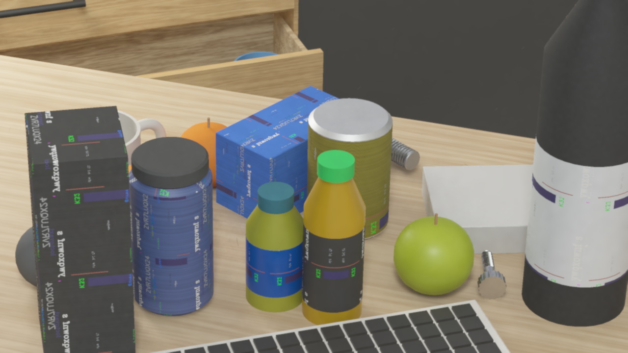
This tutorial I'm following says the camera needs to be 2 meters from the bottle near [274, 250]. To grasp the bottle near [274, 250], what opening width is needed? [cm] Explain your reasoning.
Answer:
Distance ≈ 154.3 cm
Opposite edges: (246, 247), (302, 247)
Apparent size = 302 − 246 = 56 px
Focal length ≈ 1860 px
True size = distance × apparent size ÷ focal length = 154.3 × 56 ÷ 1860 = 4.6 cm
